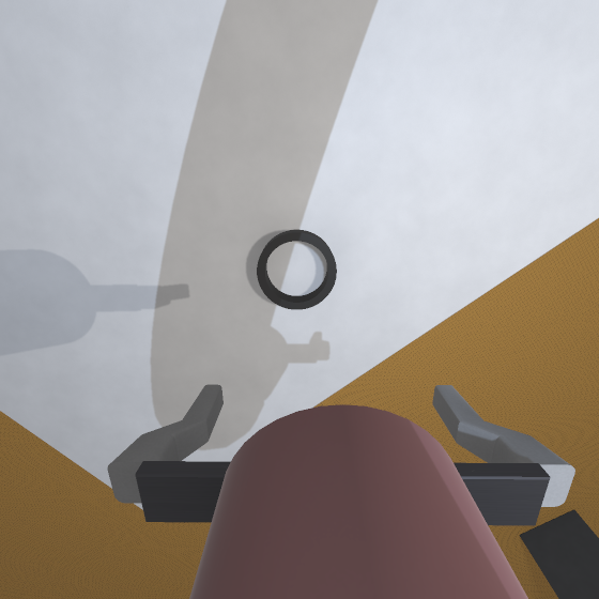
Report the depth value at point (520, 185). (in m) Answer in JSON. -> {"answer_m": 0.362}
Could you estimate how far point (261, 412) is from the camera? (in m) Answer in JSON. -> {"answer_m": 0.474}
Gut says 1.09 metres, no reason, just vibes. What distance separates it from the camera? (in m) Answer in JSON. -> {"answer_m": 0.474}
